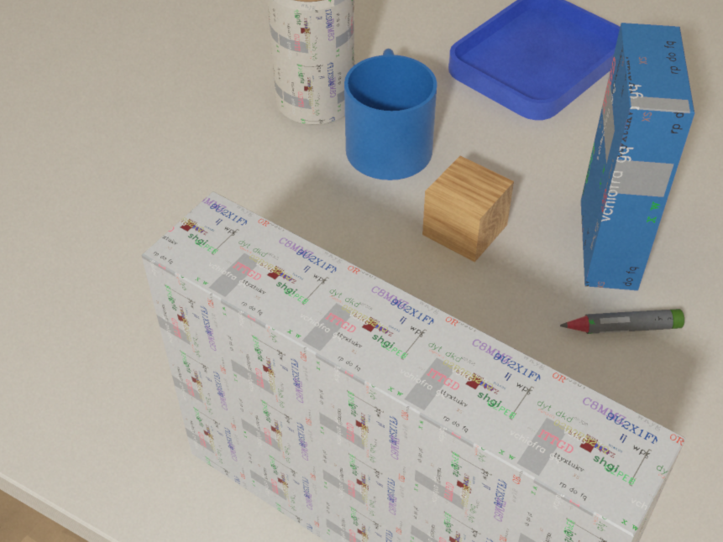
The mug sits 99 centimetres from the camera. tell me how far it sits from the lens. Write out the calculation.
Depth ≈ 99.0 cm (given)
So the depth is 99.0 cm.
